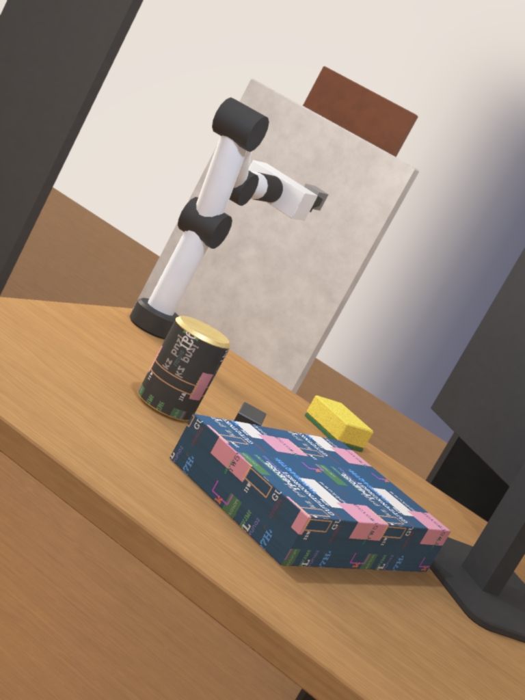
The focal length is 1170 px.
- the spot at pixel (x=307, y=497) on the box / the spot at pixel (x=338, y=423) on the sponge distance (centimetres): 48.5
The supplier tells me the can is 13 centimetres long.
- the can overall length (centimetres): 13
